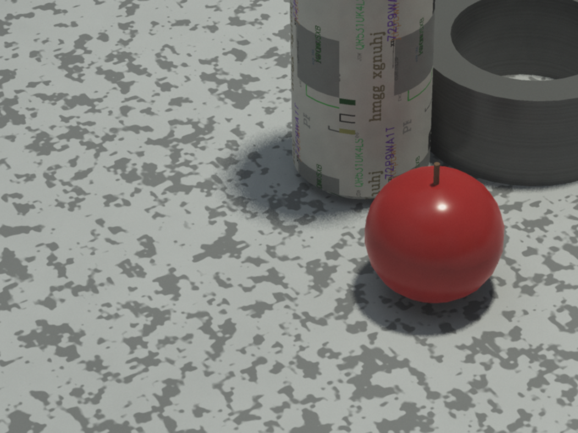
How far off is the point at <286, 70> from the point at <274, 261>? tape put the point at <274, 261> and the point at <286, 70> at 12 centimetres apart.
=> The answer is 12 centimetres.
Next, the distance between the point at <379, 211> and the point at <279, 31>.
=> It comes to 17.4 centimetres.
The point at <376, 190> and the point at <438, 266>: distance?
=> Straight line: 7.2 centimetres.
